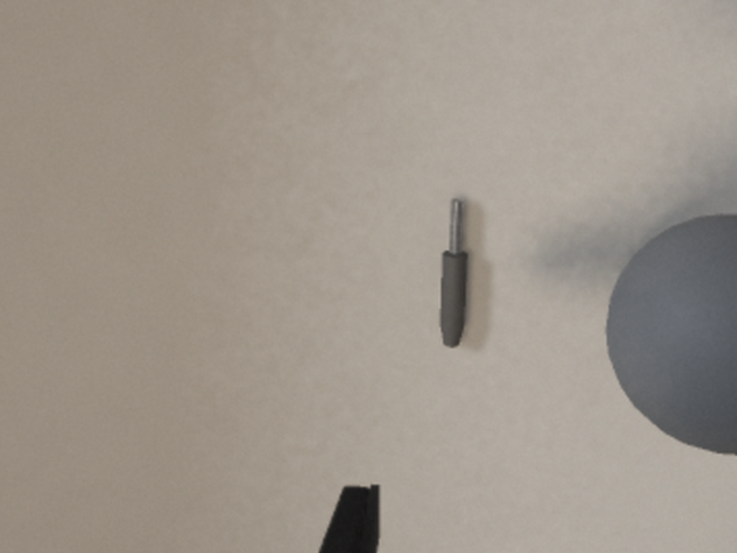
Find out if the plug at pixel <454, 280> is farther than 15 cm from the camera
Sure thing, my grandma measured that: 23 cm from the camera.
yes
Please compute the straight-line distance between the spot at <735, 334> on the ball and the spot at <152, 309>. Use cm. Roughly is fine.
18 cm
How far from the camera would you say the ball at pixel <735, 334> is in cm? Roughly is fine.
17 cm
